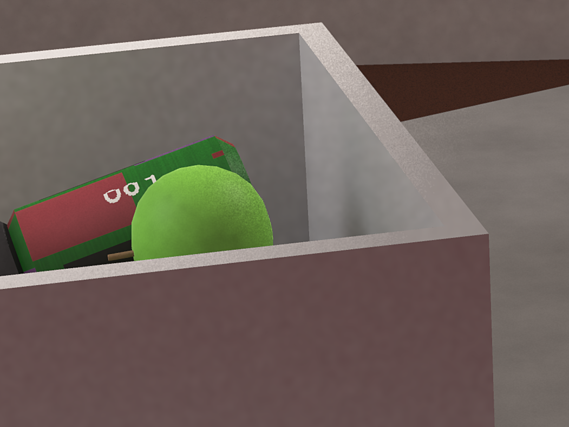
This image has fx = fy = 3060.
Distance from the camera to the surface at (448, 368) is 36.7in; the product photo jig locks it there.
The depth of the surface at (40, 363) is 35.7in.
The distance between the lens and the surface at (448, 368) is 36.7in.
